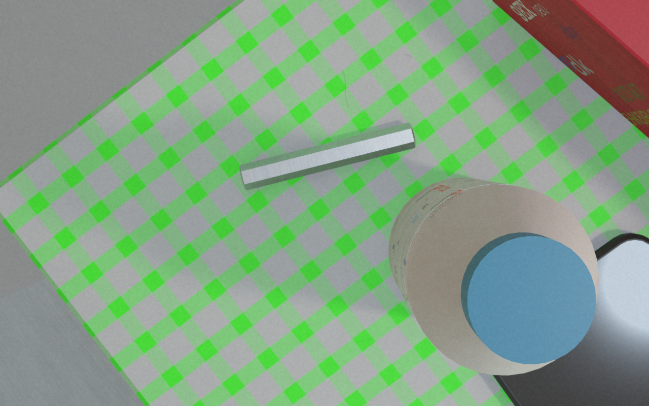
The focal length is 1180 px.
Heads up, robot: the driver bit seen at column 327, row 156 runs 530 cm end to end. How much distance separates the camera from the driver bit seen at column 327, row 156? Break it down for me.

530 cm can't be right, so I'll go by the picture.
Physical span: about 6.1 cm
Edges: (241, 178), (413, 134)
Span in the image = sqrt((413 - 241)^2 + (178 - 134)^2) = 178 px
Distance = focal length * physical span / span in the image = 1180 * 6.1 / 178 = 40.4 cm
